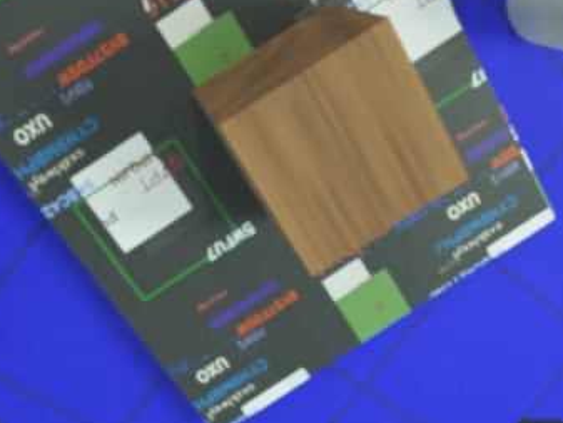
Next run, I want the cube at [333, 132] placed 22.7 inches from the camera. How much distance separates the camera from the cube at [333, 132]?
That's 7.5 inches.
